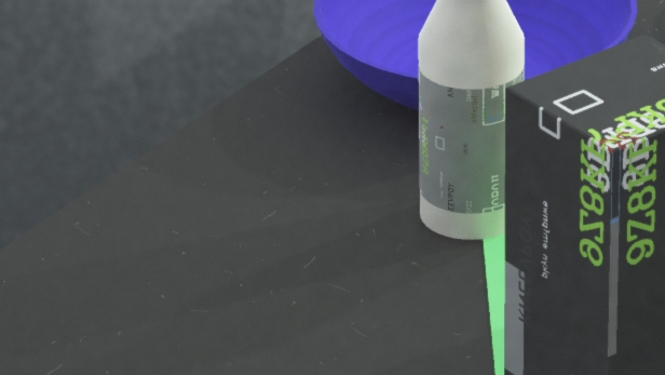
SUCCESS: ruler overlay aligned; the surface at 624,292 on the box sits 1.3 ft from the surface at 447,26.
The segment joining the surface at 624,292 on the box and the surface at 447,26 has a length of 1.3 ft.
